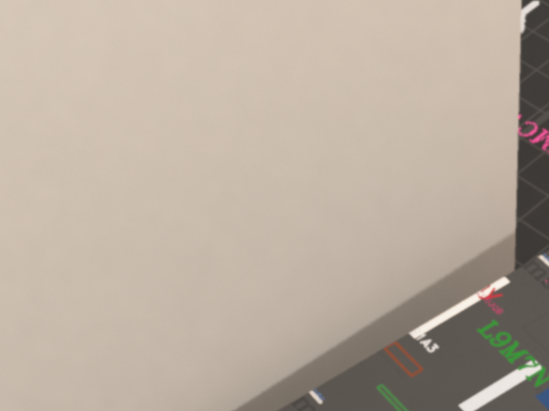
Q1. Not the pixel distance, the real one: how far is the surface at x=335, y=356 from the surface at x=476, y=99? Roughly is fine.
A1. Roughly 8 cm in a straight line.

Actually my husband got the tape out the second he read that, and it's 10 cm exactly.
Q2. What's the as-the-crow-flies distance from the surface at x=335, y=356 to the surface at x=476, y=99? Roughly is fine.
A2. No need to estimate: it's 10 cm.

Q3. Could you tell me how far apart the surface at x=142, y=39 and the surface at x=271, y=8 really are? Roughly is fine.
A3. I get 4 cm.

